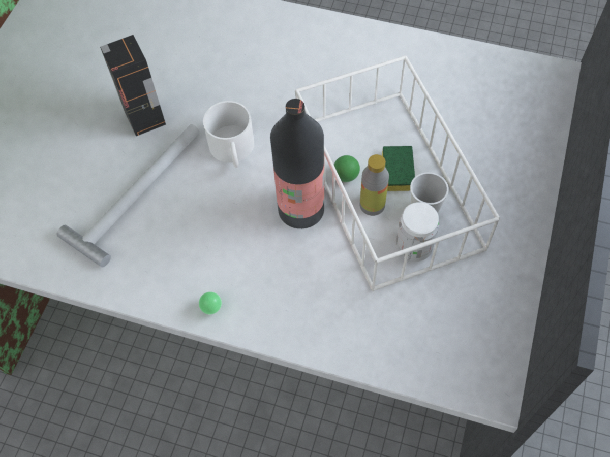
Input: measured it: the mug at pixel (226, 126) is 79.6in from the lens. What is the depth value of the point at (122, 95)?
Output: 73.7in
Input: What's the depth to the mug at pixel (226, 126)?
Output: 79.6in
